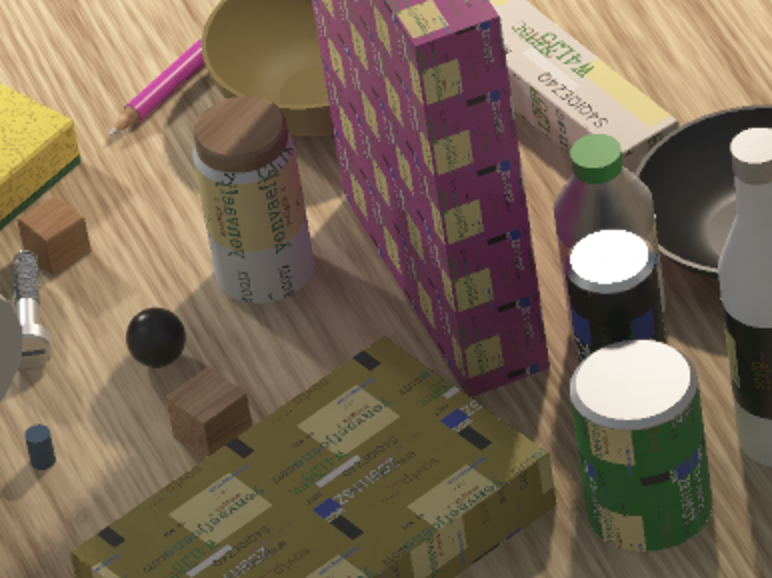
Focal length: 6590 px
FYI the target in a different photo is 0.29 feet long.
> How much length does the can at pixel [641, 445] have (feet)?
0.4 feet.
